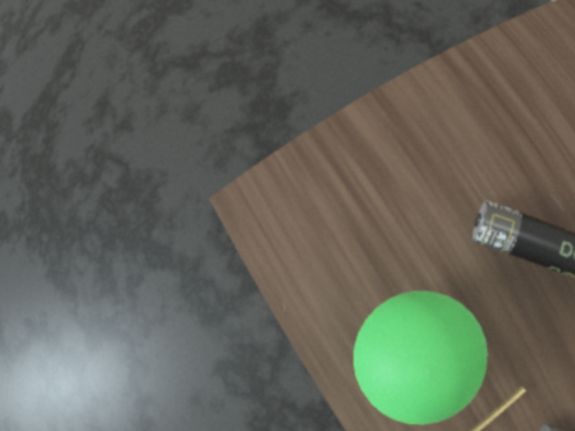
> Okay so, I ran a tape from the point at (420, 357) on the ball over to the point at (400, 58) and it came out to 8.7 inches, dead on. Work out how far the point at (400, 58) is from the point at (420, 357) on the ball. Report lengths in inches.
8.7 inches
